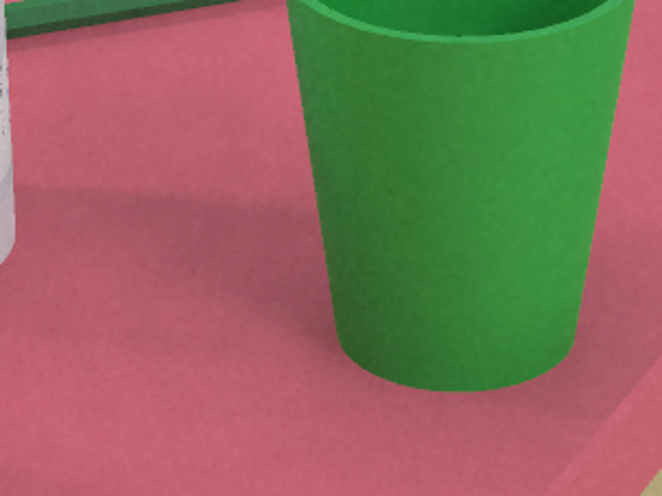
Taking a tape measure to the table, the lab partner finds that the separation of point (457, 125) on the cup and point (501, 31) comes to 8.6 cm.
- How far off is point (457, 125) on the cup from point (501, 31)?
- 8.6 cm
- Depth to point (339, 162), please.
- 100.4 cm
